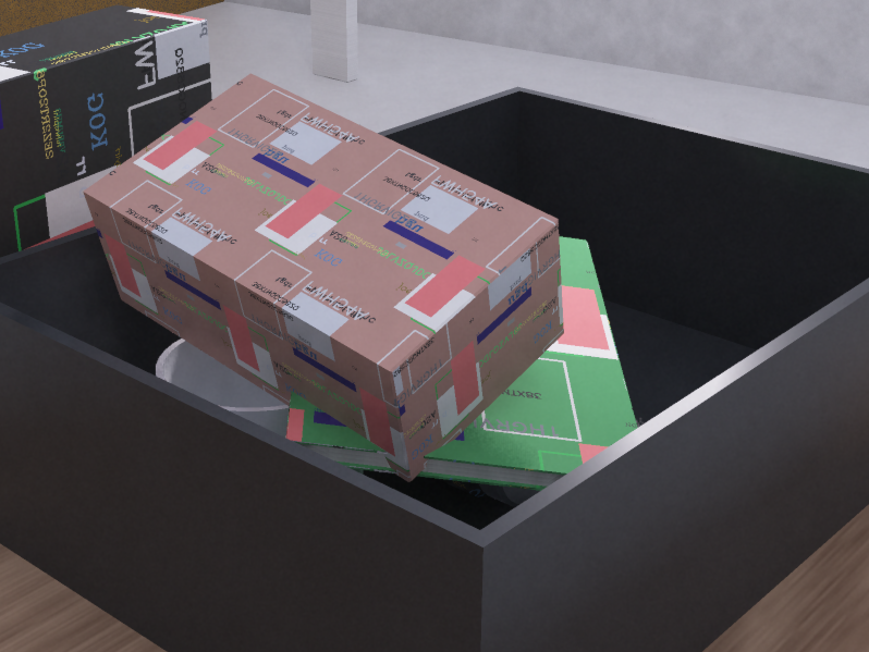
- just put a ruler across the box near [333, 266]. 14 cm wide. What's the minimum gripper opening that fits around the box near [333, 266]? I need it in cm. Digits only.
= 14
